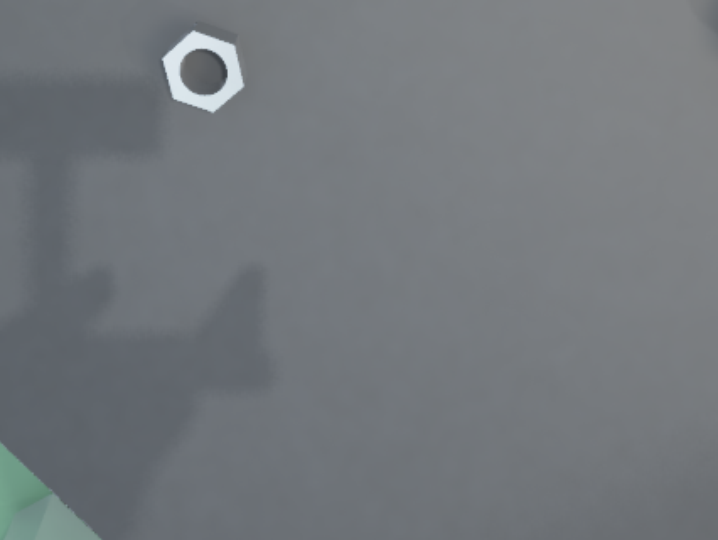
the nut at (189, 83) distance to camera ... 0.33 m
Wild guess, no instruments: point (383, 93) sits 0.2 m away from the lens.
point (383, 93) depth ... 0.34 m
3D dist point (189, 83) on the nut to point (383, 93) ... 0.07 m
